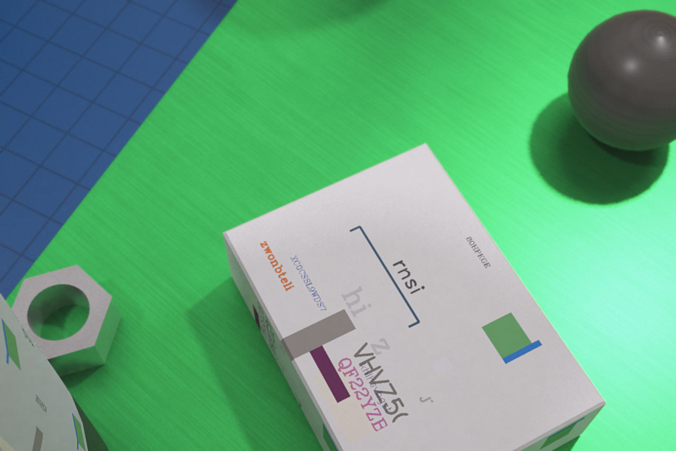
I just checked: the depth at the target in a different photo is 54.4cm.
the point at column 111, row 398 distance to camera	25.6cm.
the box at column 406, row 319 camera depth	23.9cm.
